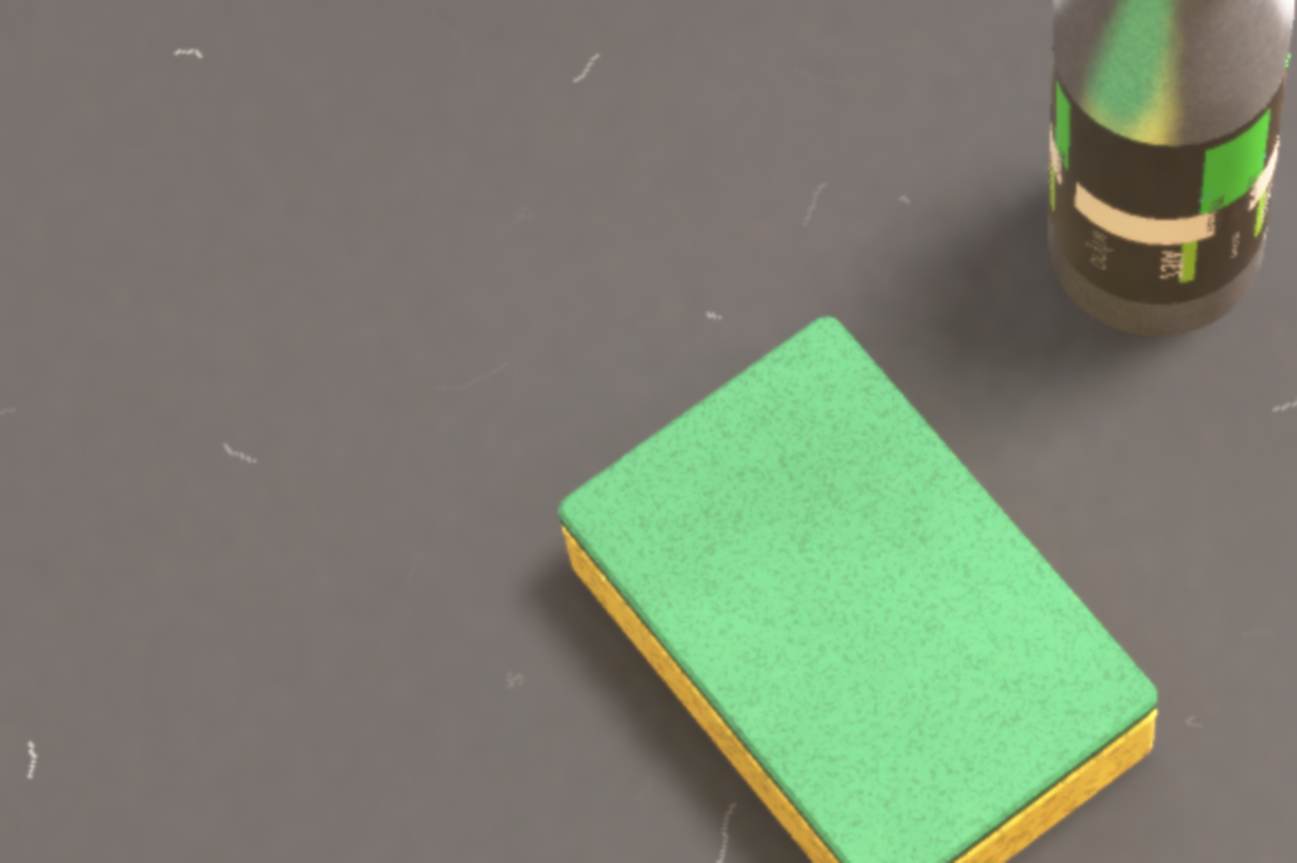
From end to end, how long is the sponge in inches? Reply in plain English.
The true length of the sponge, not its pixel size, is 4.2 in.
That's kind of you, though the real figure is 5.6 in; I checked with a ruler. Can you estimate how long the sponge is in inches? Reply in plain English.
The longest visible dimension of the sponge is 5.6 in.
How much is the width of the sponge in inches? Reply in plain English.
For the sponge, the width is 3.7 in.
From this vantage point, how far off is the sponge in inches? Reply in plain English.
The distance between the lens and the sponge is 41.5 in.
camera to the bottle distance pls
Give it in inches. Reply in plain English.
Seen from the camera, the bottle lies at a depth of 39.4 in.
